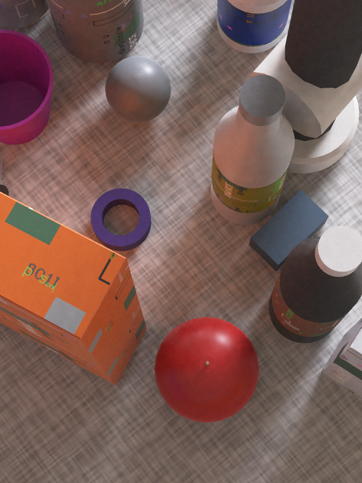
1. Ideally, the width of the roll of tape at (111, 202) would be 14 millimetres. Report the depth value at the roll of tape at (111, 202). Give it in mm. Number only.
899
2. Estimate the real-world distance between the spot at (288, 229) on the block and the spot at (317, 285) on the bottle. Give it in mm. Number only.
168
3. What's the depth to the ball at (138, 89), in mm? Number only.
881
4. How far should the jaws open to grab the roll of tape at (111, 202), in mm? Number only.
50
